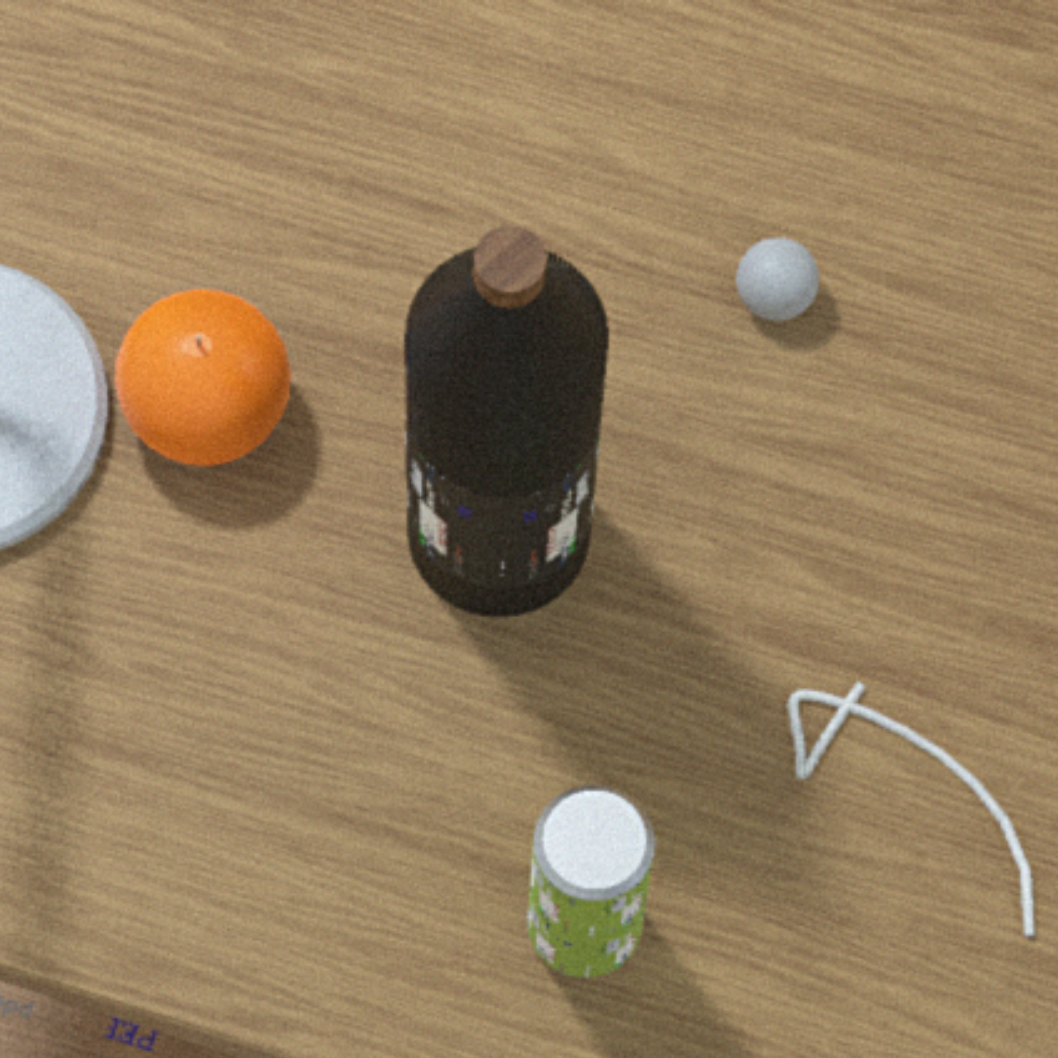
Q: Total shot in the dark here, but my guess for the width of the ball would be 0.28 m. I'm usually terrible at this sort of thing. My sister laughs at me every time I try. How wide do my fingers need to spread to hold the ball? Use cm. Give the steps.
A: Depth ≈ 215.1 cm
Edges: (737, 278), (817, 278)
Span in pixels = 817 - 737 = 80 px
Focal length ≈ 4480 px
Physical span = depth · span in pixels / focal length = 215.1 · 80 / 4480 = 3.8 cm
